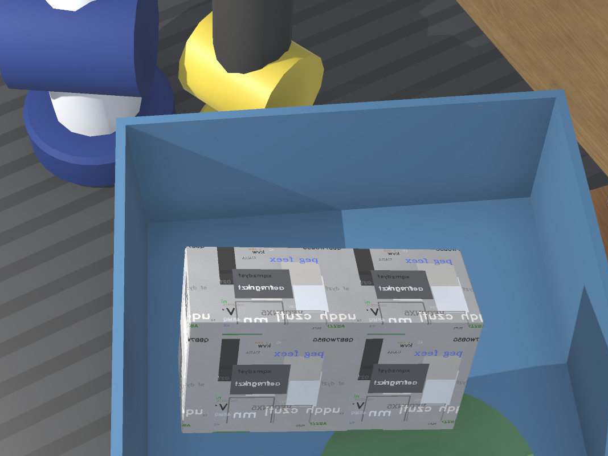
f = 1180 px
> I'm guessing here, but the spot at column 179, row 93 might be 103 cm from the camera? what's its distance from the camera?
I'd say 94.9 cm.
